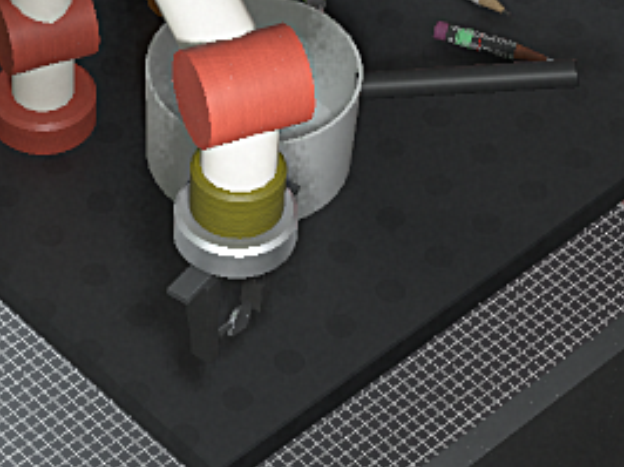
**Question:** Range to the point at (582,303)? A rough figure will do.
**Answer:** The depth is 313 cm.

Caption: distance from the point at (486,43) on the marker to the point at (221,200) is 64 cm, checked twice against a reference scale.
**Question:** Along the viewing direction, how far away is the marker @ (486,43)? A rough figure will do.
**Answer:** 256 cm from the camera.

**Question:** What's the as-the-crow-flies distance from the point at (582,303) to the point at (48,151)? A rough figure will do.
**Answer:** I get 106 cm.

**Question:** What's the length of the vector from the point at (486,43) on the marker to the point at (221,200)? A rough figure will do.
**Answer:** Straight line: 64 cm.

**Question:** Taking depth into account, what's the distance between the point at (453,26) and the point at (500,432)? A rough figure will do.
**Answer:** Straight line: 64 cm.

